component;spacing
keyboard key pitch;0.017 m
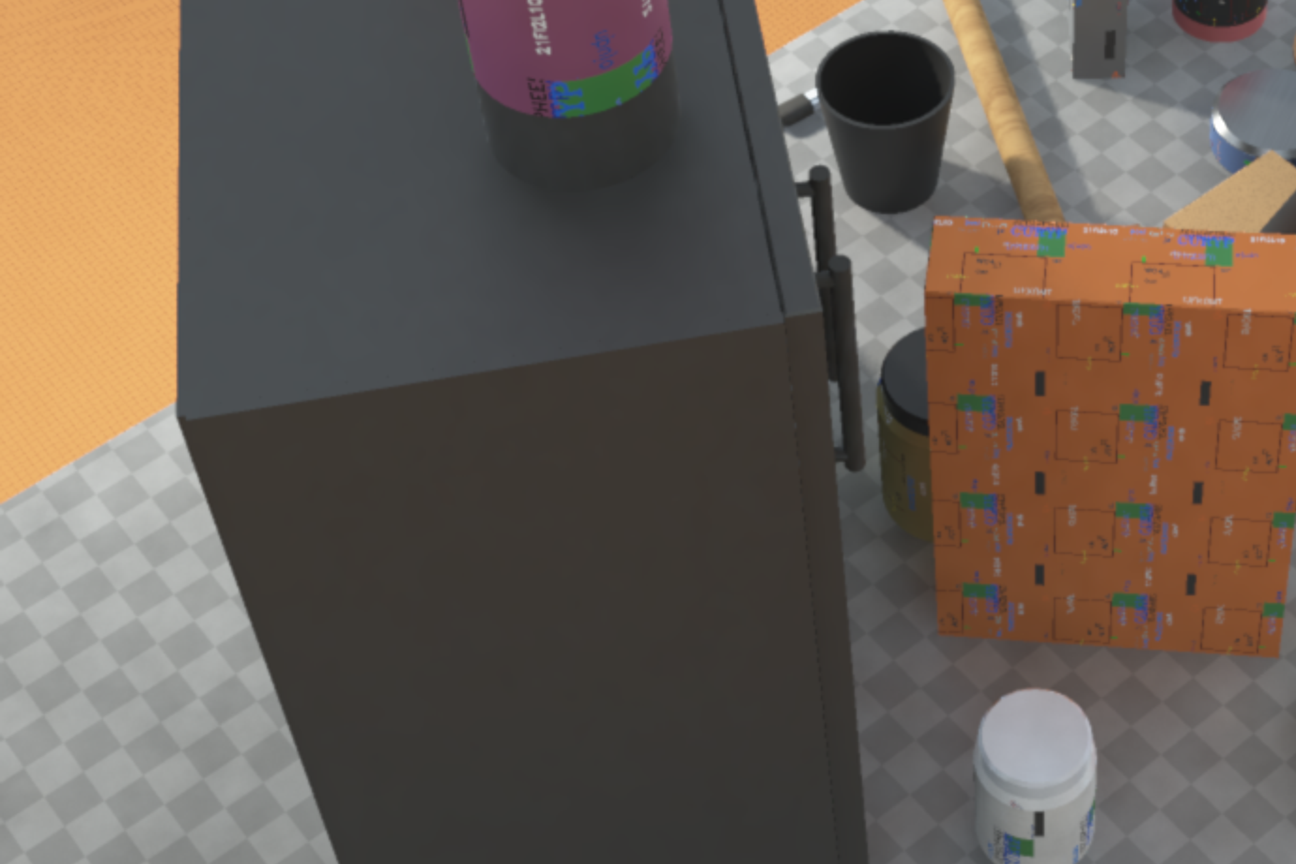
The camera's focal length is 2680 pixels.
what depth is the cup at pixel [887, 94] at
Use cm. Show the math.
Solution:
Actual size ≈ 12.0 cm
Edge pixels: (885, 30), (885, 213)
Apparent size = 213 − 30 = 183 px
Depth = focal length × actual size / apparent size = 2680 × 12.0 / 183 = 175.7 cm
